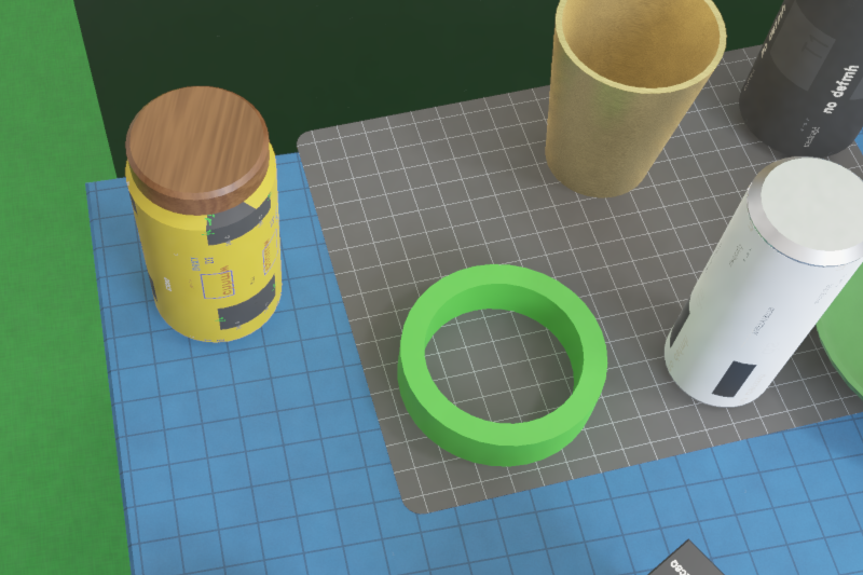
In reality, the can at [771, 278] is 5.2 cm wide.
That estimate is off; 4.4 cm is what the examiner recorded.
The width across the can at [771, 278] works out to 4.4 cm.
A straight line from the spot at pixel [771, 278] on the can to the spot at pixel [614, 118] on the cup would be 10.8 cm long.
